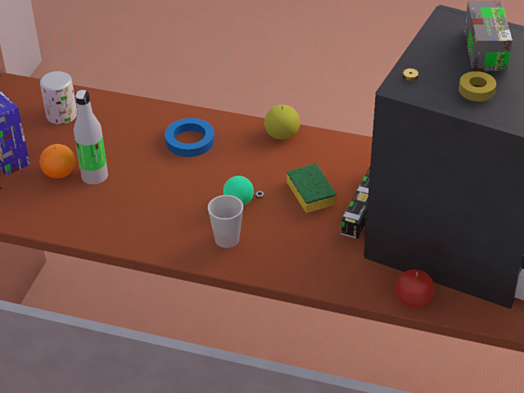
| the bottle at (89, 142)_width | 0.06 metres |
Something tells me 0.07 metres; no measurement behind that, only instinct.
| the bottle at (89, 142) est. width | 0.06 metres |
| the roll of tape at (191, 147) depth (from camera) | 2.5 metres |
